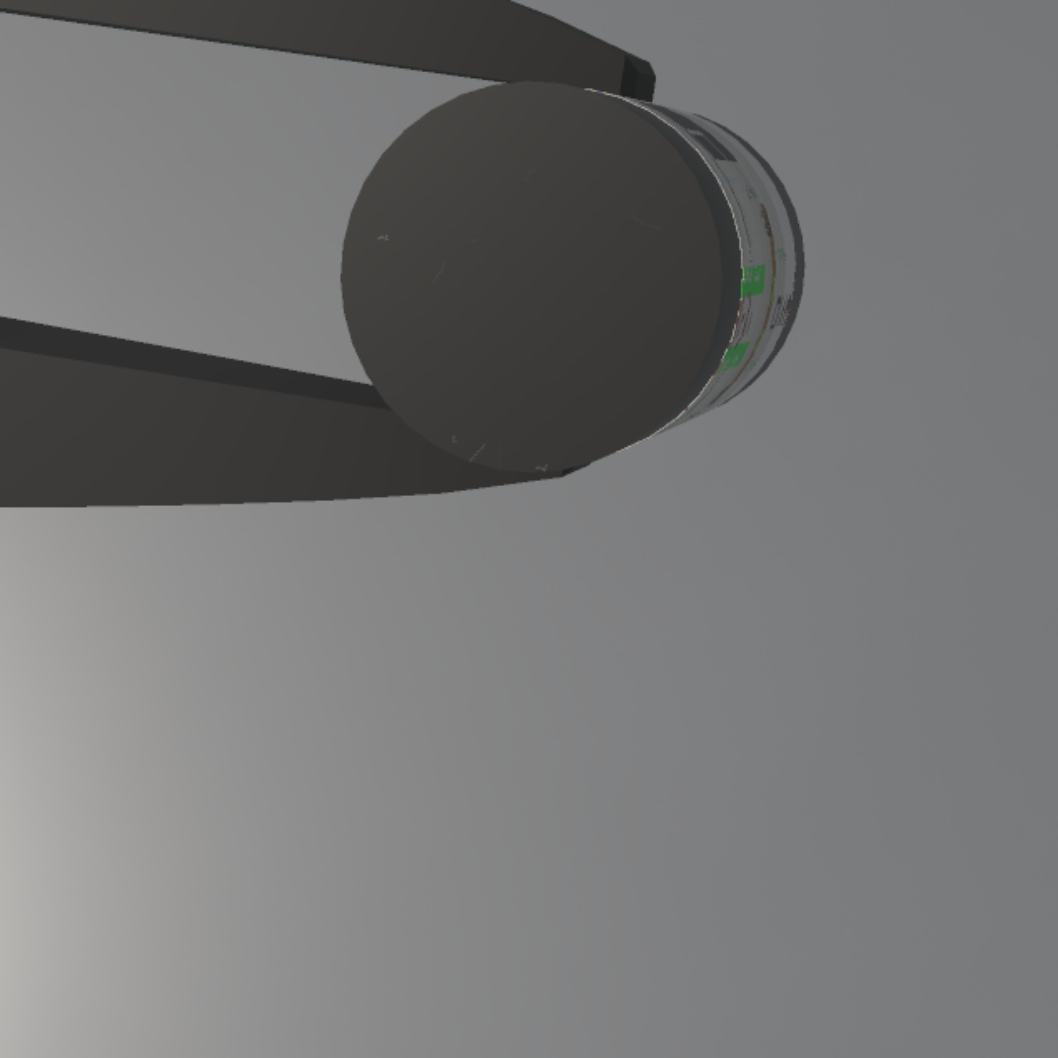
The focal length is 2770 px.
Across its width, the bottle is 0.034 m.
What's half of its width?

0.017 m.

